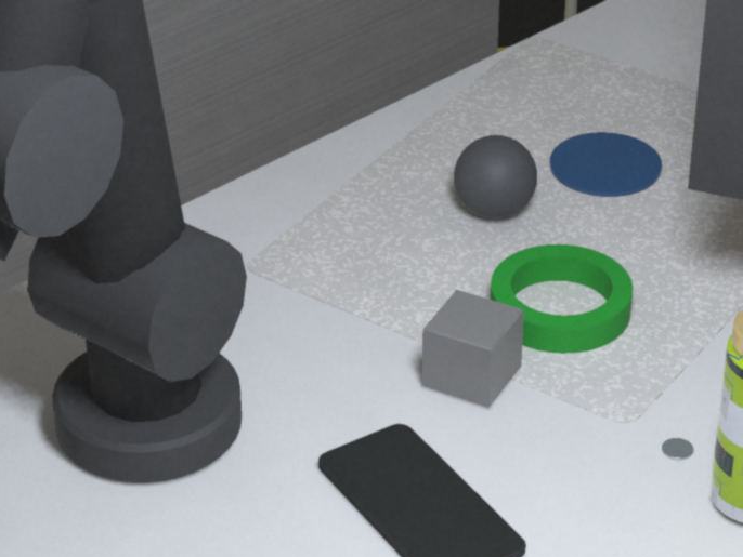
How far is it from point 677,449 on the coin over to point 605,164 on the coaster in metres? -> 0.36 metres
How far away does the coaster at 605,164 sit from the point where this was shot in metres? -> 1.84 metres
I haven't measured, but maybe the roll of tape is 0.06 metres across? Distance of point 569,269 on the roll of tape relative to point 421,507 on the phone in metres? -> 0.29 metres
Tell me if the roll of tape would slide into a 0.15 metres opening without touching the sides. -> yes
